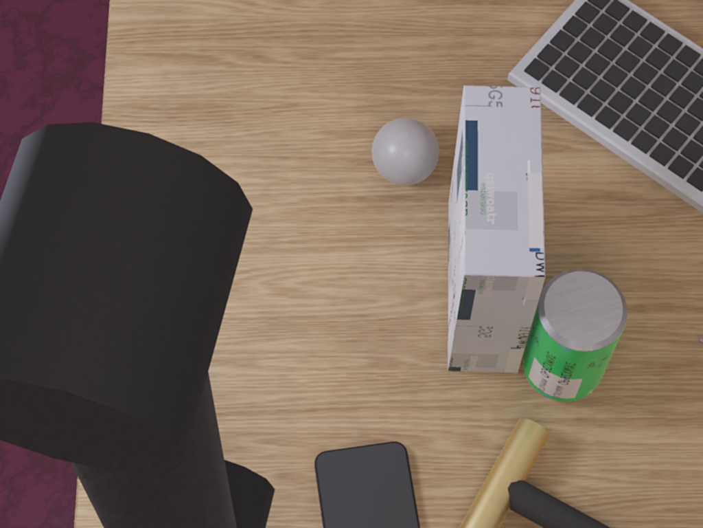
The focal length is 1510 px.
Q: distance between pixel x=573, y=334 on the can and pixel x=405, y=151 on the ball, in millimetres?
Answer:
233 mm
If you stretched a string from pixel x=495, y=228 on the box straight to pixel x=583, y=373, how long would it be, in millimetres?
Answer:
159 mm
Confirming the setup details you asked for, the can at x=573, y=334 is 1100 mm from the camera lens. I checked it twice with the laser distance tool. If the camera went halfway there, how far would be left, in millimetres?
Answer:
550 mm
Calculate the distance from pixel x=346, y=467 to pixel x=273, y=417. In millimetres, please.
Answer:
72 mm
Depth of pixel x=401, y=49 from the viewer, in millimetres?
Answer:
1341 mm
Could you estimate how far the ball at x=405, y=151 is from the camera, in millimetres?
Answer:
1239 mm
